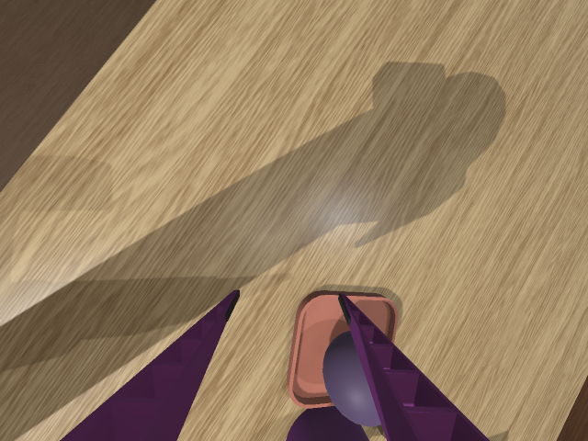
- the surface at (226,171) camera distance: 0.176 meters.
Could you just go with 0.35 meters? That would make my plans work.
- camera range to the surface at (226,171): 0.176 meters.
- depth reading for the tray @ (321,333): 0.205 meters.
